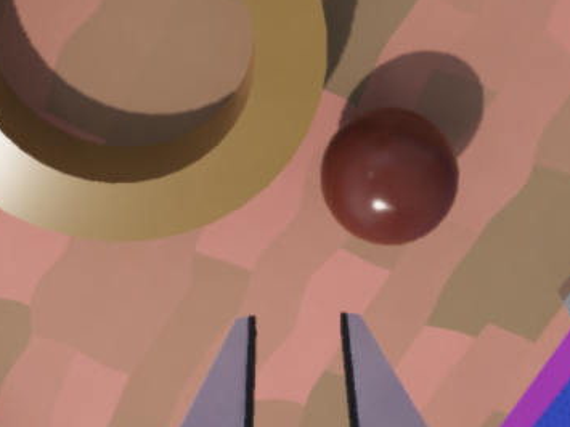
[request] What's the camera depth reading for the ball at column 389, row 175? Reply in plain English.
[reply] About 25.8 cm from the camera.
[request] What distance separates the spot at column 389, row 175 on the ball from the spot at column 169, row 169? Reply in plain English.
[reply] Around 6.2 cm, point to point.
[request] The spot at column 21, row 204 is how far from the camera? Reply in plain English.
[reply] The spot at column 21, row 204 sits about 27.3 cm away.
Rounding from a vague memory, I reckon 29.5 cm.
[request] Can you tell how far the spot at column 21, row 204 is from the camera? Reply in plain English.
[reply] 27.3 cm, roughly.
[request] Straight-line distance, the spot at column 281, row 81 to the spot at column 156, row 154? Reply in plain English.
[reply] About 4.9 cm apart.
